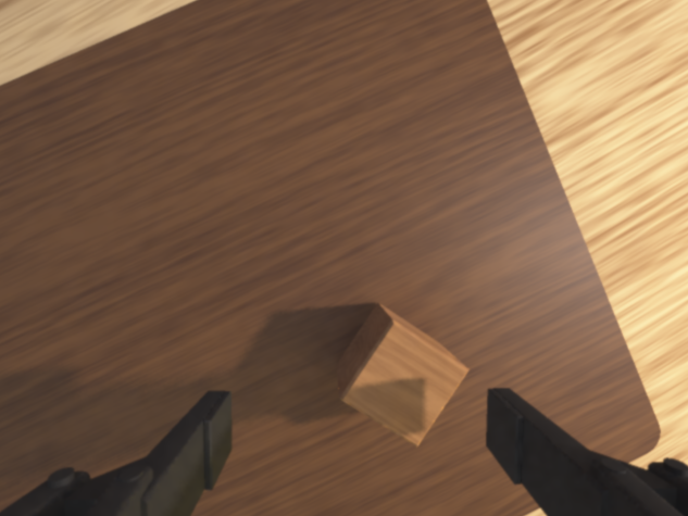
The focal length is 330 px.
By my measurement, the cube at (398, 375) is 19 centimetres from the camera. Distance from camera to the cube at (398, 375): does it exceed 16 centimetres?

Yes

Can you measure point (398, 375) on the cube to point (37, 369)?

24.7 centimetres

